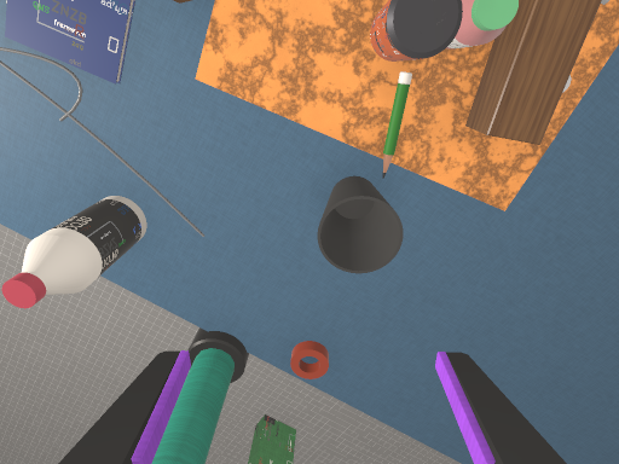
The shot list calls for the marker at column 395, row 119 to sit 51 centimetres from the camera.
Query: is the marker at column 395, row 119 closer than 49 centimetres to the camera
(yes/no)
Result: Yes
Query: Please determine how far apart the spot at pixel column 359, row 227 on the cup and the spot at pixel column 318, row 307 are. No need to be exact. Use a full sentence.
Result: In the real scene, the spot at pixel column 359, row 227 on the cup and the spot at pixel column 318, row 307 are separated by 15 centimetres, point to point.
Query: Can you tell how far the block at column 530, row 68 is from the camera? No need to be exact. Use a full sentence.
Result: The block at column 530, row 68 sits 33 centimetres from the camera.
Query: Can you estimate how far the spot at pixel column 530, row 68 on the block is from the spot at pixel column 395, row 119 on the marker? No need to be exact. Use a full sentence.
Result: The segment joining the spot at pixel column 395, row 119 on the marker and the spot at pixel column 530, row 68 on the block has a length of 13 centimetres.
